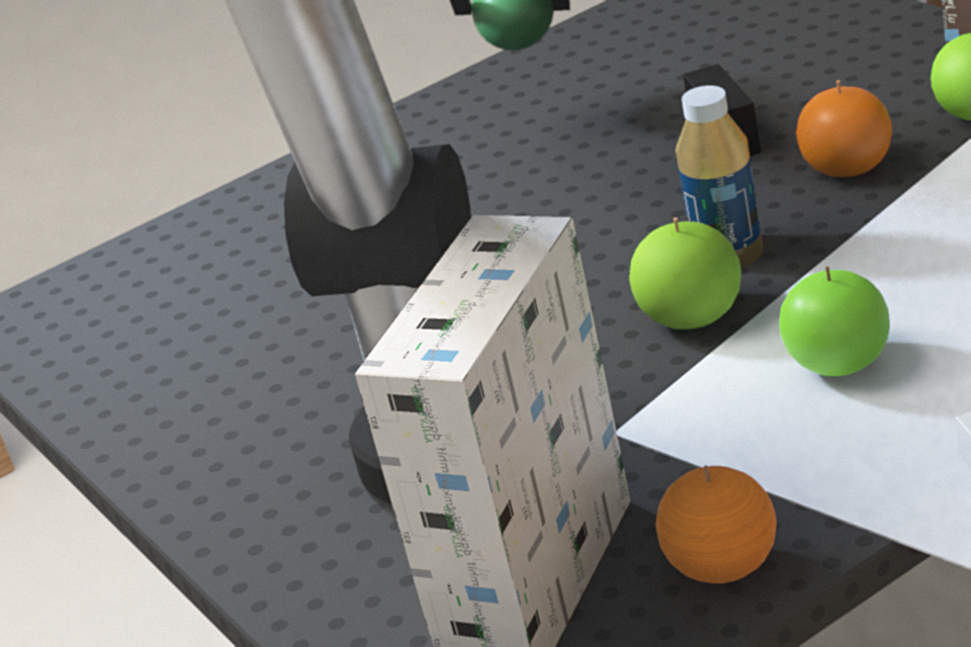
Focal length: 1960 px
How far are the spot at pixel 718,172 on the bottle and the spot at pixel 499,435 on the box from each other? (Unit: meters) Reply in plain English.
0.41 metres
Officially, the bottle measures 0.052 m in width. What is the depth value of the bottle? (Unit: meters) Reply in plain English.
It's 1.435 metres away.
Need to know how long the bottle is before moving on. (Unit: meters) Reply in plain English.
0.114 metres end to end.
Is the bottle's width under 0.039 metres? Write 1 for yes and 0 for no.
0
